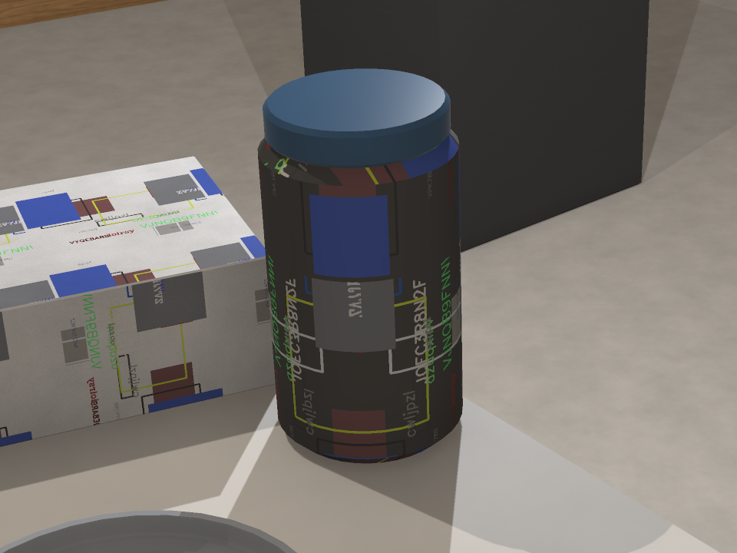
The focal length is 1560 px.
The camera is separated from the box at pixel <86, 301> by 663 millimeters.
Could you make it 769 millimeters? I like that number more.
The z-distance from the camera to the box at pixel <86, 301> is 663 millimeters.
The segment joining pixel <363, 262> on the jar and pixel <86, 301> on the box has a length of 132 millimeters.
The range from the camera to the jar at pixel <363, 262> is 605 millimeters.
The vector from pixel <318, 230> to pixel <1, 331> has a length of 150 millimeters.
